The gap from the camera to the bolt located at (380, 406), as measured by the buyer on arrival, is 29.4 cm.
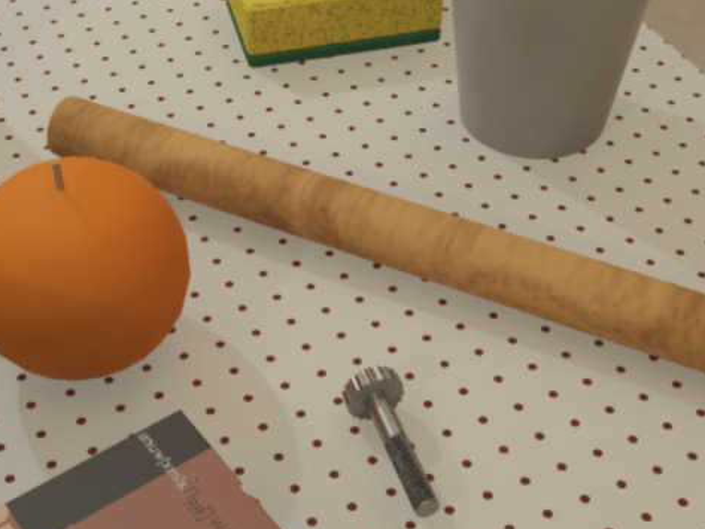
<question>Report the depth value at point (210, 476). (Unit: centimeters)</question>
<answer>26.3 centimeters</answer>
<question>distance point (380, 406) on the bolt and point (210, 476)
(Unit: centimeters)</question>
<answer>5 centimeters</answer>
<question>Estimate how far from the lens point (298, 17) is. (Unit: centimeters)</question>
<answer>40.6 centimeters</answer>
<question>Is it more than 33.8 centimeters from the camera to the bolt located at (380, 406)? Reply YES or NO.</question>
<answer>NO</answer>
